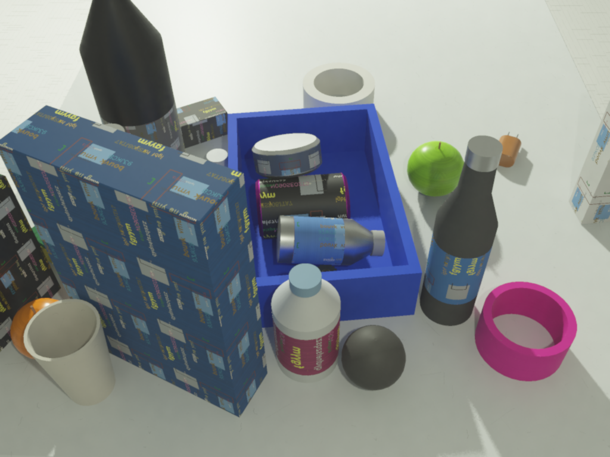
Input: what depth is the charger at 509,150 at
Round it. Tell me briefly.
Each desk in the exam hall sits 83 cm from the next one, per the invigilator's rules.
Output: 86 cm from the camera.
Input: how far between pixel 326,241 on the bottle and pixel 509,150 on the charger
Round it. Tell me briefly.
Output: I'd say 33 cm.
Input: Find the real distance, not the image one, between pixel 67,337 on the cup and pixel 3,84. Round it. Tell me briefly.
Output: roughly 192 cm
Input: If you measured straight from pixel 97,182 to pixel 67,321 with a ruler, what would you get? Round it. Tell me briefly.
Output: 22 cm
